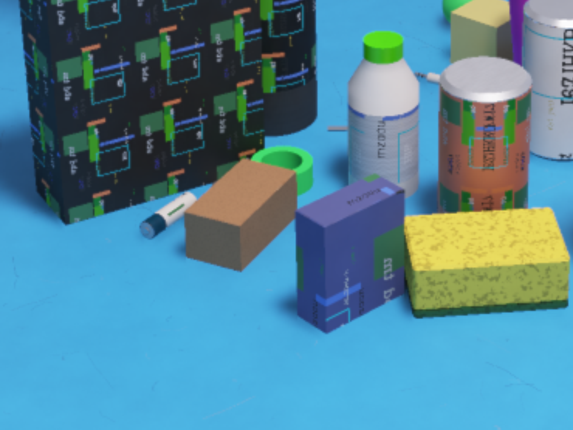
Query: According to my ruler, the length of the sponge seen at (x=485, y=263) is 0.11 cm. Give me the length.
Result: 0.11 cm can't be right. It looks like about 0.11 m.
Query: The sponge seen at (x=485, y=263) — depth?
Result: about 1.29 m
